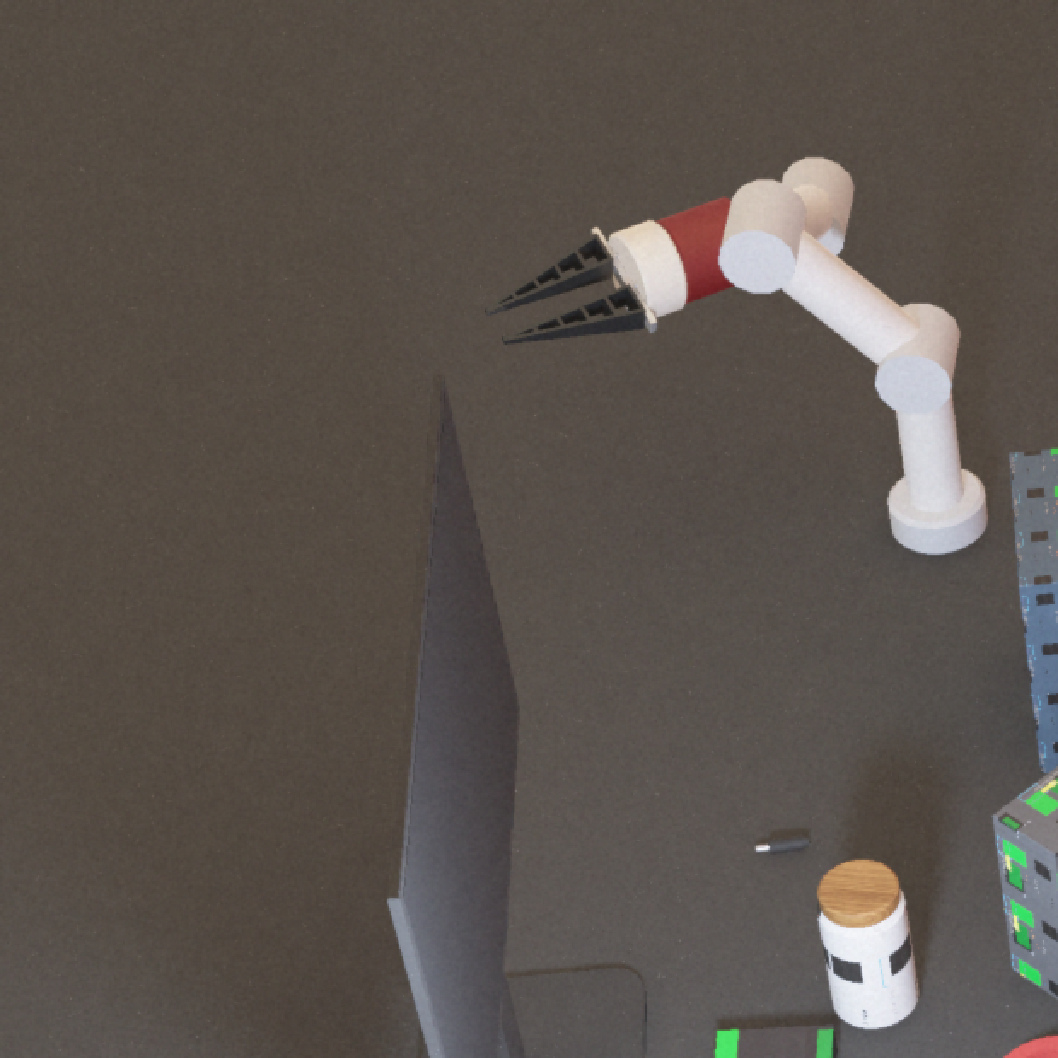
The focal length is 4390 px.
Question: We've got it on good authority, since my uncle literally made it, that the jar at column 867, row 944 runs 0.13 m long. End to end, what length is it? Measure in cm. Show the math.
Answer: True span: about 13.0 cm (given)
Answer: 13.0 cm
